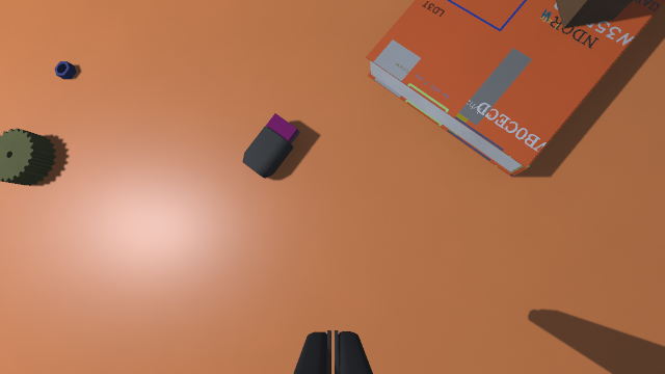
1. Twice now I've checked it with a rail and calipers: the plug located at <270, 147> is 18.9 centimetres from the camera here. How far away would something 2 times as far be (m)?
0.378 meters.
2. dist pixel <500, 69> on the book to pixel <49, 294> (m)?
Roughly 0.311 meters.
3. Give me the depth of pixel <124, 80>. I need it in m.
Roughly 0.233 meters.
